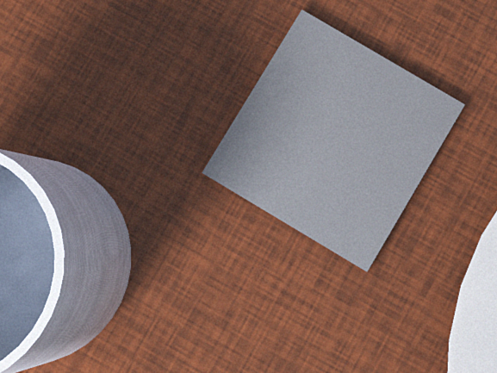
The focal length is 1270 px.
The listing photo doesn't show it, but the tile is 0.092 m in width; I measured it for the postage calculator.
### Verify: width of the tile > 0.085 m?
yes

